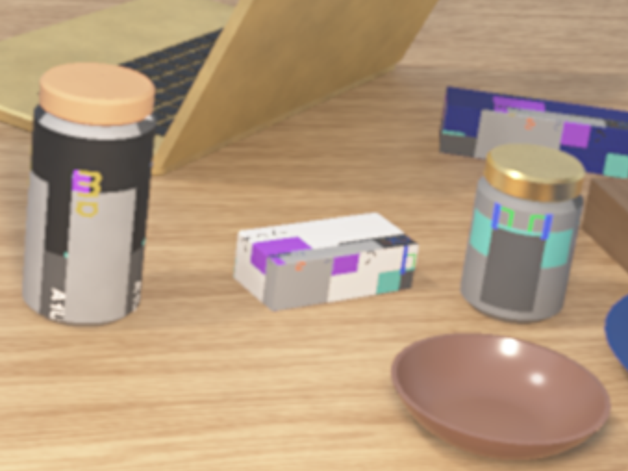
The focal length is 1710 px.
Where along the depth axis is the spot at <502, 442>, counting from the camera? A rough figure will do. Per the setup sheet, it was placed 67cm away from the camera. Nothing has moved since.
That's 67cm.
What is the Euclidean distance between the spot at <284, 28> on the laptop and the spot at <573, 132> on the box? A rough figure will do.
Straight line: 19cm.
